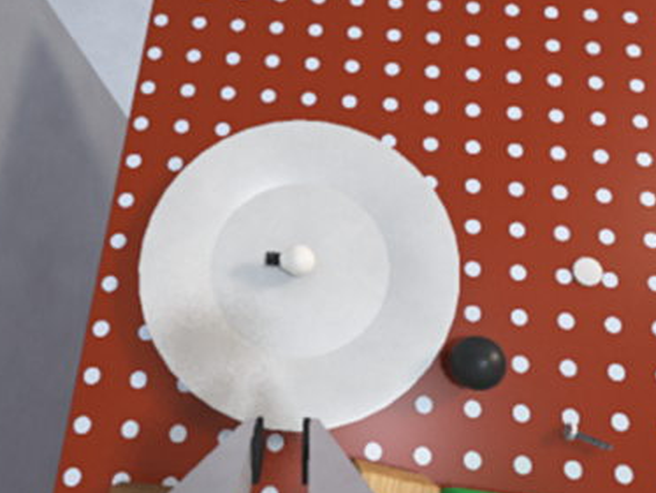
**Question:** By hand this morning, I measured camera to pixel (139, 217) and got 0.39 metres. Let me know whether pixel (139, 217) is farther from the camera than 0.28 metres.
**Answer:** yes

